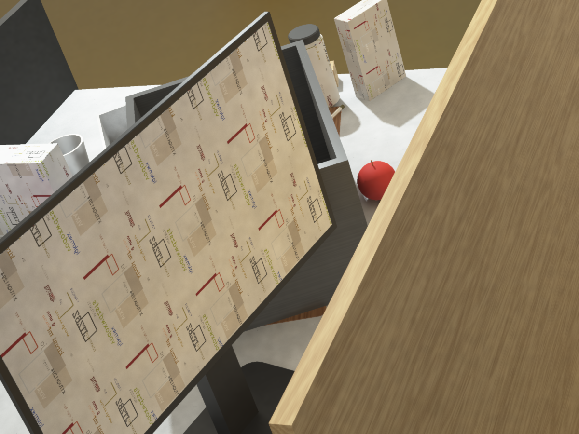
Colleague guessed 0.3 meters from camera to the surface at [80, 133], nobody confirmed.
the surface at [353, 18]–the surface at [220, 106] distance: 0.7 meters.
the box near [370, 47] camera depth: 2.1 meters.
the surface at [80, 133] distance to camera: 2.4 meters.
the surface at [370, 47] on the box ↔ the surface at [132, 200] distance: 0.9 meters.
